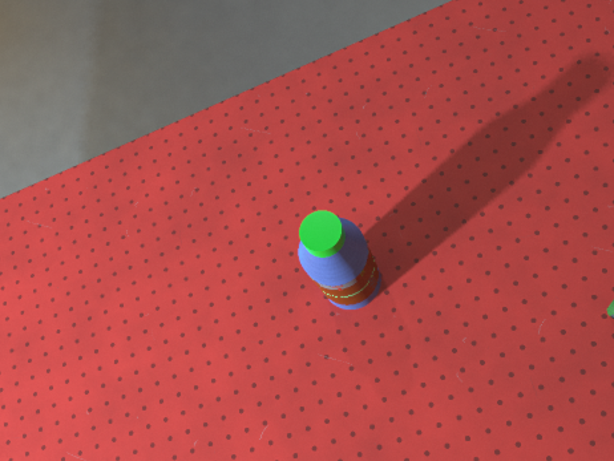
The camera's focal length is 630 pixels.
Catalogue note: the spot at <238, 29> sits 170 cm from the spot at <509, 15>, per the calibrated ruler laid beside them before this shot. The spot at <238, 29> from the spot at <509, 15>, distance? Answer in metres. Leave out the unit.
1.7
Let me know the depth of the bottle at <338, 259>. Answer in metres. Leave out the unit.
0.599
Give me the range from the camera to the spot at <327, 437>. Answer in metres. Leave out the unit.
0.67
